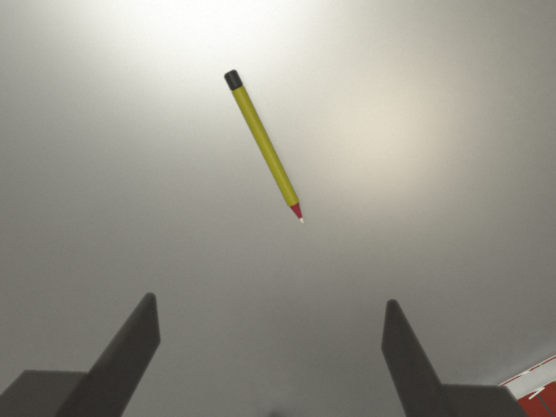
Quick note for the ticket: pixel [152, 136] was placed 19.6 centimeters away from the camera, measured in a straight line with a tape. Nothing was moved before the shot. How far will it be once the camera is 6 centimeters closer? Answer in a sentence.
That would be 13.6 centimeters.
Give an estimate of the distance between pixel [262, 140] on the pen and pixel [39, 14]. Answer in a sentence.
I get 13.1 centimeters.
